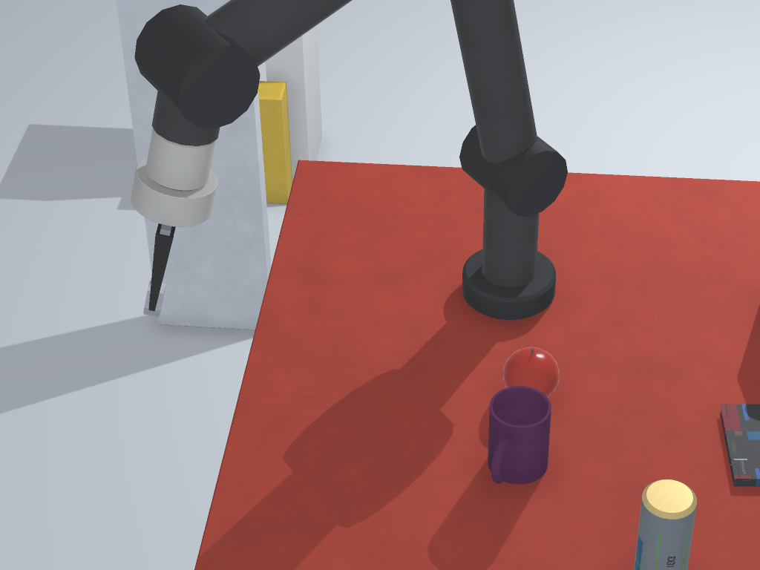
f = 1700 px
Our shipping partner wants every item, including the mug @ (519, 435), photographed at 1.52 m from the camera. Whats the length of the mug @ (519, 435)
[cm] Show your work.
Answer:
Depth ≈ 185.8 cm
Endpoints: (518, 484), (521, 386)
Apparent size = √((521 − 518)² + (484 − 386)²) = 98 px
Physical size = depth × apparent size / focal length = 185.8 × 98 / 1700 = 10.7 cm
